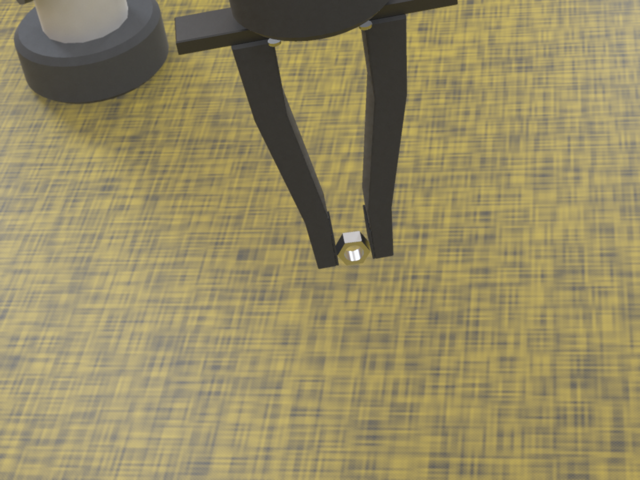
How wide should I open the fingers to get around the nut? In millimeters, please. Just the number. 14
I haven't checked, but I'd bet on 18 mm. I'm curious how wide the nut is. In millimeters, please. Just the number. 14
